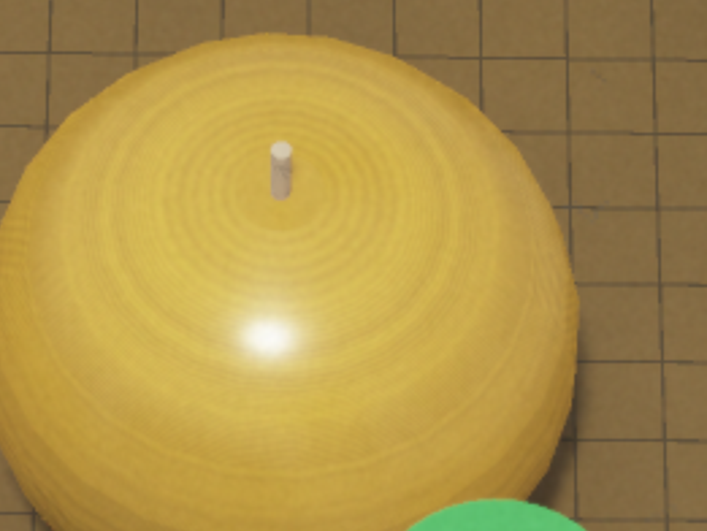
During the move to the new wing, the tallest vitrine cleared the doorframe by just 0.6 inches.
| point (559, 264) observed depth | 28.2 inches. |
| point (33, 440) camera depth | 27.9 inches. |
